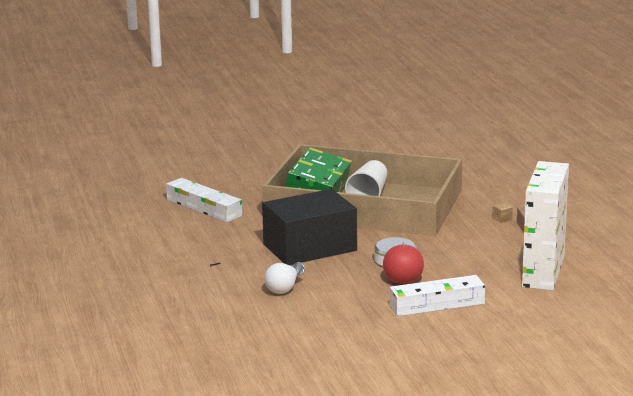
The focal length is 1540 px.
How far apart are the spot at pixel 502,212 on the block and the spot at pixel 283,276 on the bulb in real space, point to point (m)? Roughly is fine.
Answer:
0.6
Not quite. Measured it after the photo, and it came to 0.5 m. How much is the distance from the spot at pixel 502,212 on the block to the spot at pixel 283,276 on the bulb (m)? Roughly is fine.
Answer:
0.5
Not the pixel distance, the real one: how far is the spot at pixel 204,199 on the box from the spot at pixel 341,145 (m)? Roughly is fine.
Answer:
0.4
